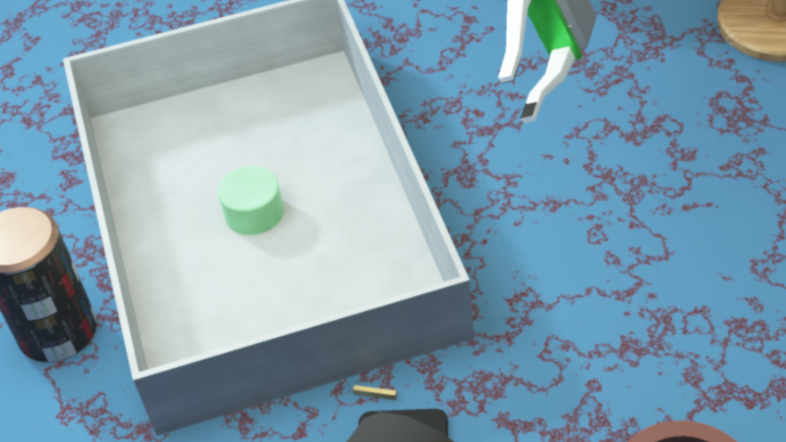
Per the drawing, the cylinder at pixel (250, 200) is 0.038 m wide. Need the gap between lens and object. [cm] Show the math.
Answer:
Real size = 3.8 cm (as stated)
Opposite edges: (221, 208), (280, 193)
Size in the image = √((280 - 221)² + (208 - 193)²) = 61 px
Focal length ≈ 1360 px
Distance = focal length × real size / size in the image = 1360 × 3.8 / 61 = 84.7 cm
